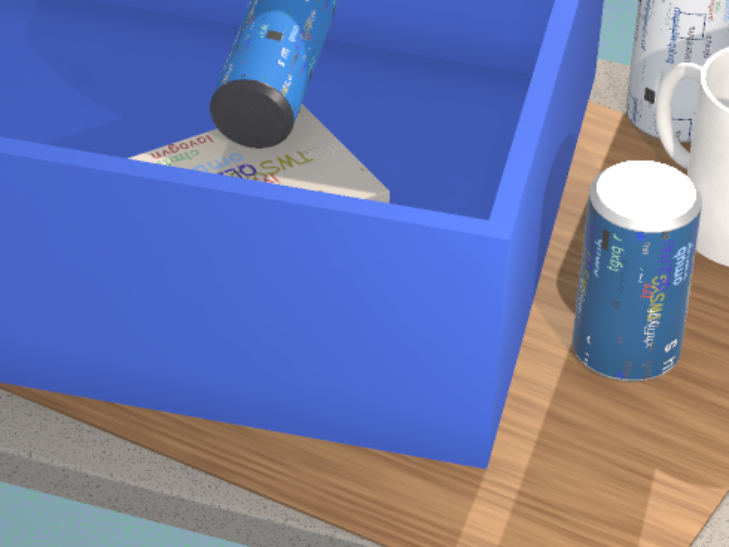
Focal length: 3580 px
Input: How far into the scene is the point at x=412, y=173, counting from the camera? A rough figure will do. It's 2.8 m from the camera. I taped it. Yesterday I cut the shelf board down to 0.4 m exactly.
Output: Using the given value, 2.8 m.
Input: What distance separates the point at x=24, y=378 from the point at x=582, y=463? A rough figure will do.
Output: It comes to 0.4 m.
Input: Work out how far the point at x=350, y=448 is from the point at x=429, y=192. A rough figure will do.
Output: 0.3 m
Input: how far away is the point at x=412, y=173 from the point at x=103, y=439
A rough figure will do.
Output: 0.4 m
